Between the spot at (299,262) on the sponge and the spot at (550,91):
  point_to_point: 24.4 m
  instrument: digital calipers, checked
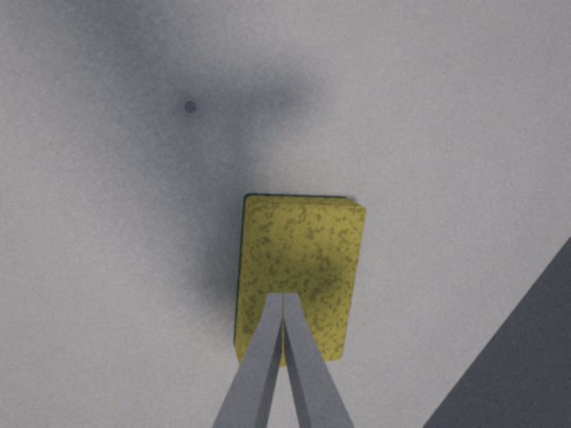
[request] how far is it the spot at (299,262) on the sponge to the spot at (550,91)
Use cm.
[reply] About 24.4 cm, going by the photo. Is 24.4 m a typo?
